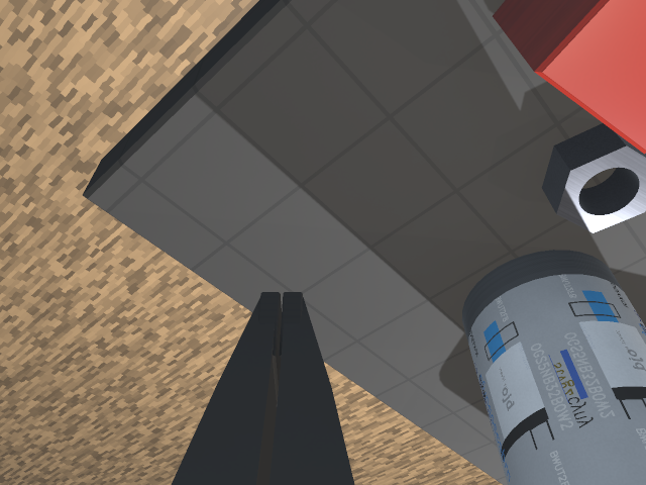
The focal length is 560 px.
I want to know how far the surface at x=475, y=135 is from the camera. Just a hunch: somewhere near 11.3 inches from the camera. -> ~7.8 inches
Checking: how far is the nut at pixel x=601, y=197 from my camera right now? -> ~8.2 inches
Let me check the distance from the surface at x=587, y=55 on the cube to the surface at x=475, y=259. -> ~4.5 inches
